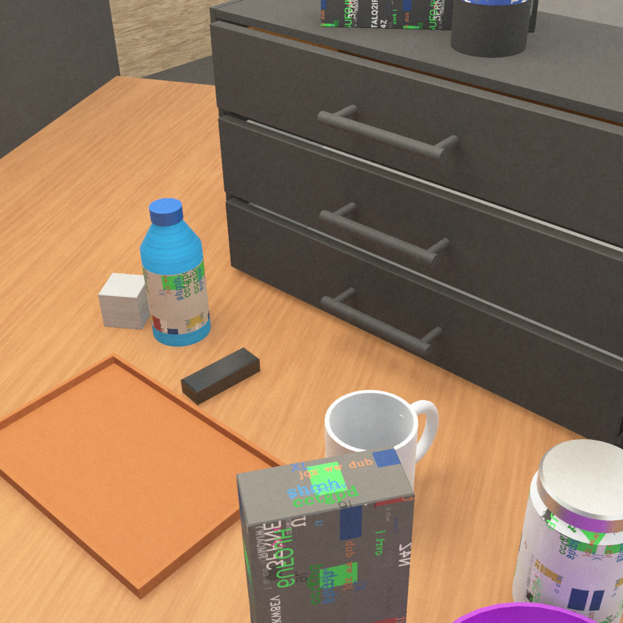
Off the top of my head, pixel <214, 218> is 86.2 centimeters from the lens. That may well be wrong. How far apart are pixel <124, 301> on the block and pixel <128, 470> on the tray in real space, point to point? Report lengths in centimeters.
20.3
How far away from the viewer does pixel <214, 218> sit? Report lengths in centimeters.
104.9
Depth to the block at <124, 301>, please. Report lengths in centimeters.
84.7
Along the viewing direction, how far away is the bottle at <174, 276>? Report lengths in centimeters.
79.5
